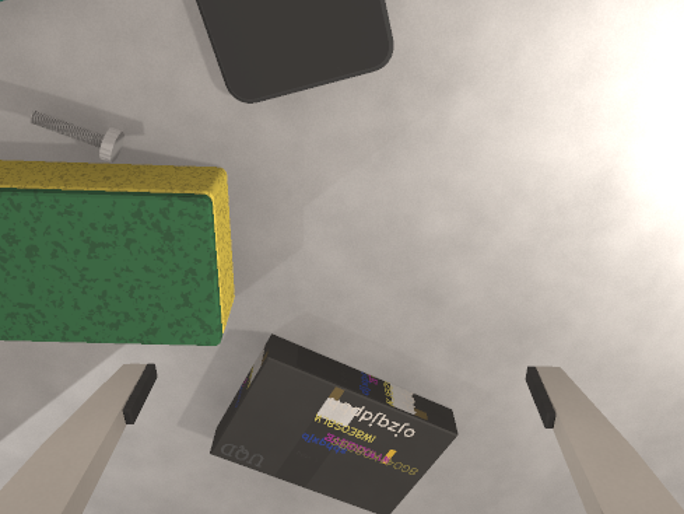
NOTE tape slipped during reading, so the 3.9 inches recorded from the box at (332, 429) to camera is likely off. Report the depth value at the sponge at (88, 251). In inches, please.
8.9

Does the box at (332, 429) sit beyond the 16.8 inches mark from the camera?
No.

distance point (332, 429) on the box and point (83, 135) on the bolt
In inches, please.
7.4

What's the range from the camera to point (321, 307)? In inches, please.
11.2

